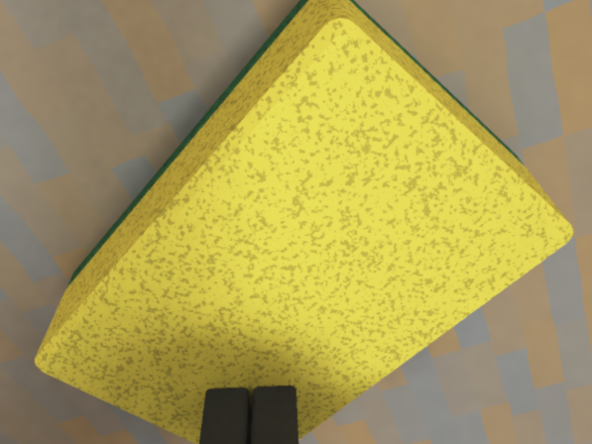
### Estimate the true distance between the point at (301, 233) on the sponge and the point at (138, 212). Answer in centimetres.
~4 centimeters

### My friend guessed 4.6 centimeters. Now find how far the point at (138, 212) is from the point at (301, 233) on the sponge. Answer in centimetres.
~4 centimeters

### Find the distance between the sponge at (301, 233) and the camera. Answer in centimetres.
~10.9 centimeters

